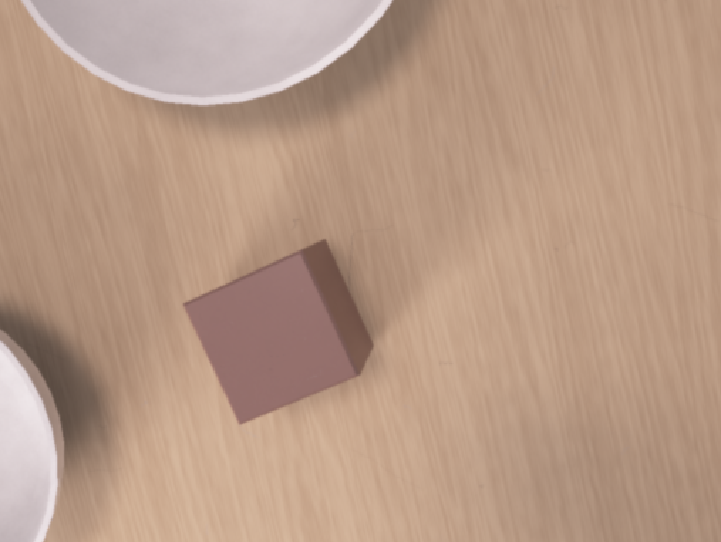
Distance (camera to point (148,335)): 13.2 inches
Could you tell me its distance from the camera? It's 13.2 inches away.
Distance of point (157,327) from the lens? The camera is 13.2 inches from point (157,327).
